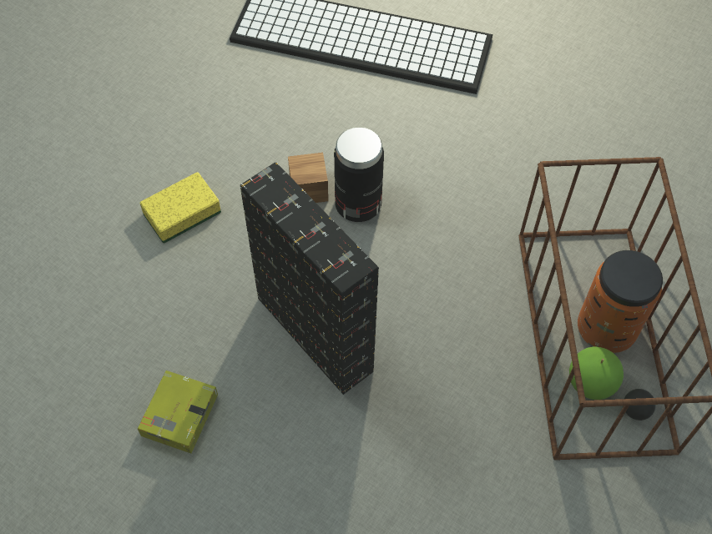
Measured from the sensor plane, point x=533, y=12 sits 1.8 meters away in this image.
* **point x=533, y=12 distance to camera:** 1.8 meters.
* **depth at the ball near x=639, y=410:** 1.4 meters.
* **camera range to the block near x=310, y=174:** 1.5 meters.
